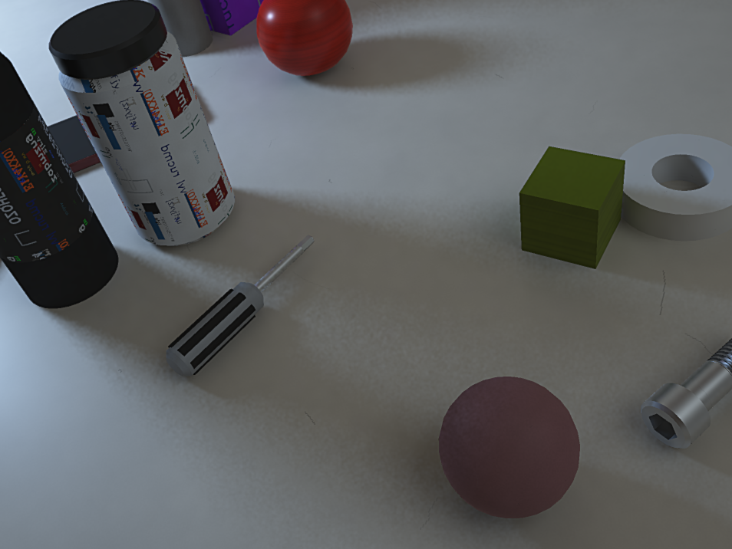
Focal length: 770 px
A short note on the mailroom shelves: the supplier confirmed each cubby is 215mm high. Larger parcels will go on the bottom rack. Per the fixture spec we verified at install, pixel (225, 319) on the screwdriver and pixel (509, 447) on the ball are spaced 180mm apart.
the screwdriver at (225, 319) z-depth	407mm.
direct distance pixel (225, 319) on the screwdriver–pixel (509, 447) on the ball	180mm.
